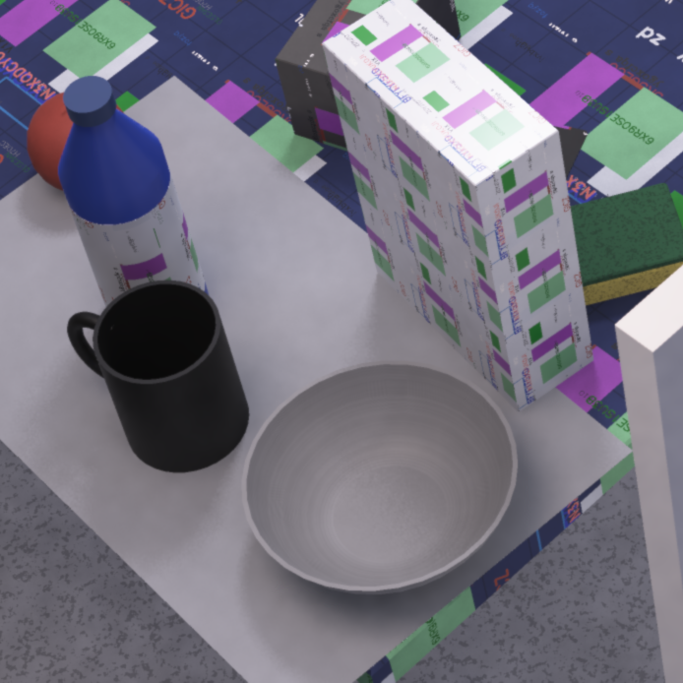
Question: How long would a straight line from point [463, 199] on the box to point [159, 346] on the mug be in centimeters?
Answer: 27 cm

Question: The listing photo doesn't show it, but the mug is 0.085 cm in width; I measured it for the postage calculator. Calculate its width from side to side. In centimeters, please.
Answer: Roughly 8 cm. The 0.085 cm figure must have the wrong number or unit.

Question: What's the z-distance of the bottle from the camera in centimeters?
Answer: 177 cm

